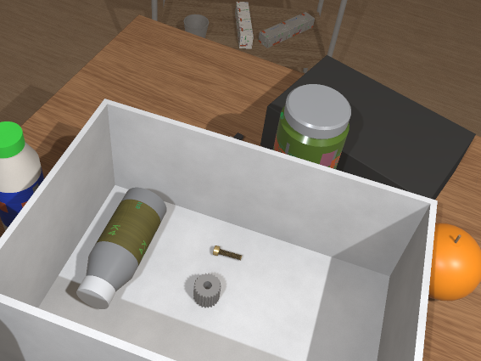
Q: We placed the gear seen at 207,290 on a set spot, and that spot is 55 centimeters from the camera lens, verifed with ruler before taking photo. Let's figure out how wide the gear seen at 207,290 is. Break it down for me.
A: Distance = 55.0 cm (given)
Endpoints: (193, 290), (220, 290)
Apparent span = 220 - 193 = 27 px
Focal length ≈ 570 px
Real span = distance · apparent span / focal length = 55.0 · 27 / 570 = 2.6 cm
